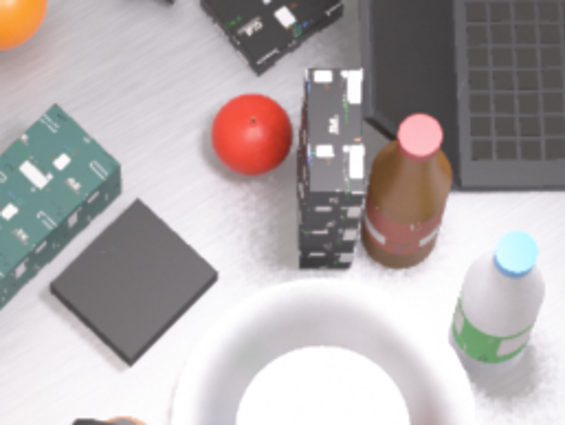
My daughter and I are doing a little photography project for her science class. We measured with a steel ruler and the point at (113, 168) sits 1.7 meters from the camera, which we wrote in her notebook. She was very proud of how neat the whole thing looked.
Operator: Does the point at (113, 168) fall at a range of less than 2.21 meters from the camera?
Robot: Yes.
